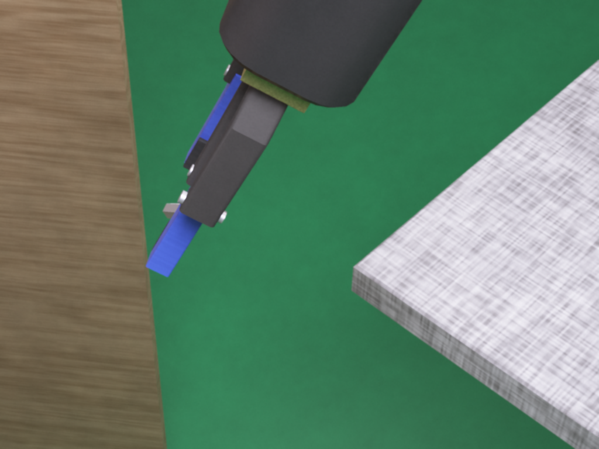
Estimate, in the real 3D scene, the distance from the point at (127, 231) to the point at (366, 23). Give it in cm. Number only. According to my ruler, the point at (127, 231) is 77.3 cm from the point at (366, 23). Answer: 77.3
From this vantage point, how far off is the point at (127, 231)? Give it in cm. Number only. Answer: 112.7
